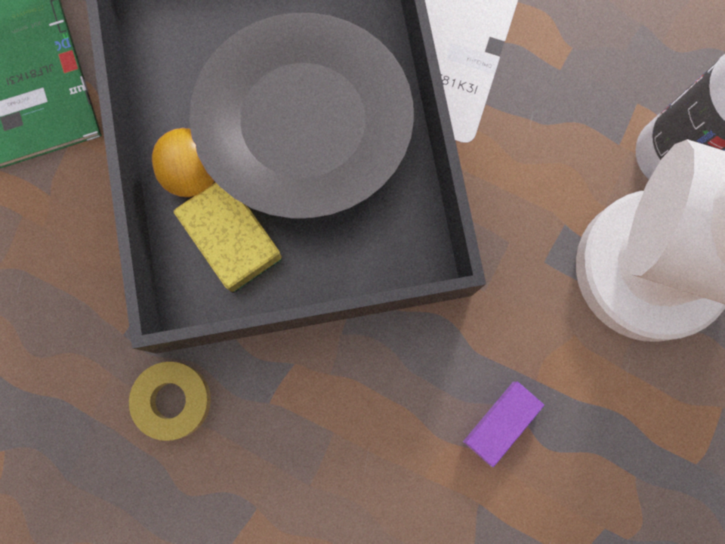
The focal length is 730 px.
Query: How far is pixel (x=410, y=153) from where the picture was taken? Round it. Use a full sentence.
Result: Seen from the camera, pixel (x=410, y=153) lies at a depth of 71 centimetres.
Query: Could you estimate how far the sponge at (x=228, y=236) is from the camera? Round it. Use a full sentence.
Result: Along the camera's viewing axis, the sponge at (x=228, y=236) is 66 centimetres out.
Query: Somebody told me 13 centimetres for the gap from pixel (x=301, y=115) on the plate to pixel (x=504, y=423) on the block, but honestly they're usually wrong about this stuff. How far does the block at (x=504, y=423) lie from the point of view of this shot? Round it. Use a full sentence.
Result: The camera sees the block at (x=504, y=423) at a depth of 65 centimetres.
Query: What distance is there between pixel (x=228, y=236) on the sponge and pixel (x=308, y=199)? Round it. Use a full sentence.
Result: The direct distance between pixel (x=228, y=236) on the sponge and pixel (x=308, y=199) works out to 8 centimetres.
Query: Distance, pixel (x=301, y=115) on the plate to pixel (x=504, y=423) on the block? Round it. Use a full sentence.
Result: As the crow flies, pixel (x=301, y=115) on the plate to pixel (x=504, y=423) on the block is 33 centimetres.
